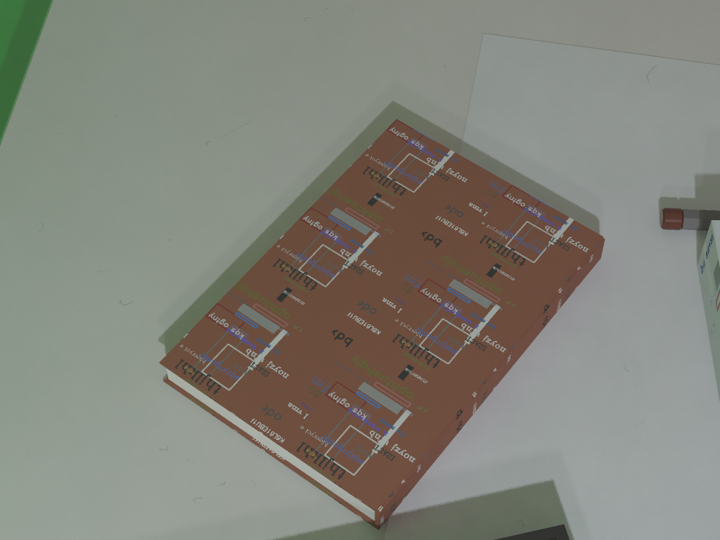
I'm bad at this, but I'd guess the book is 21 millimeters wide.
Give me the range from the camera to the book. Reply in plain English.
Around 682 millimeters.
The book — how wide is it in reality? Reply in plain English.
Probably around 124 millimeters.
